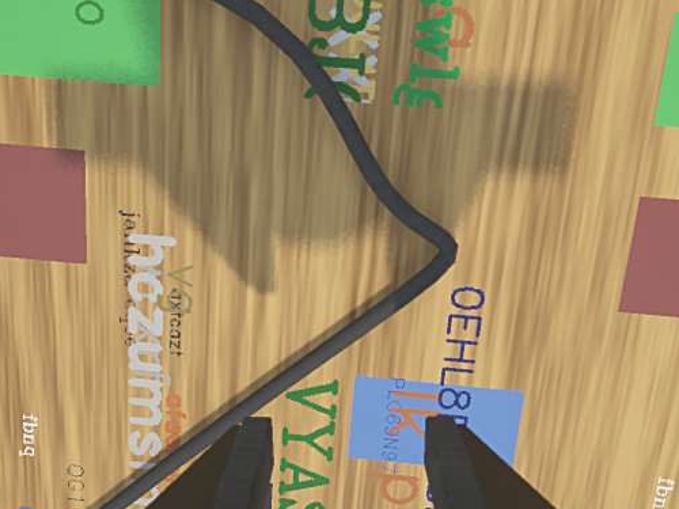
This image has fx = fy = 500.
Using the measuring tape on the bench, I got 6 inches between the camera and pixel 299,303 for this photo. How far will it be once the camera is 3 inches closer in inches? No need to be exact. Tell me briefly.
That comes to 3 inches.

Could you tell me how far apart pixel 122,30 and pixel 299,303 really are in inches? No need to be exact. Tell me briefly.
I get 4 inches.

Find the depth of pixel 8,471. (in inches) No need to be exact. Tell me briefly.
That's 7 inches.

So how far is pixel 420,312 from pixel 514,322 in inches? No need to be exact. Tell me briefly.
1 inch

